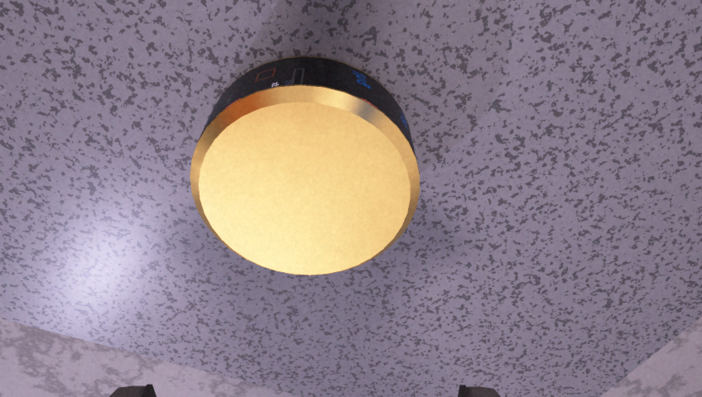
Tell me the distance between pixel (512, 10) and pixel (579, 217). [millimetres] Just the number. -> 106
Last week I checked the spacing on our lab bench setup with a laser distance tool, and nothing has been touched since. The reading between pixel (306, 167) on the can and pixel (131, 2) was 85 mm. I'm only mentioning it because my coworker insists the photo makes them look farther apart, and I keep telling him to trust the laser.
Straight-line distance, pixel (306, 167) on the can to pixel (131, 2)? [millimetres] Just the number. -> 85
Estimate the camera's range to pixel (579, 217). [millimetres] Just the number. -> 239
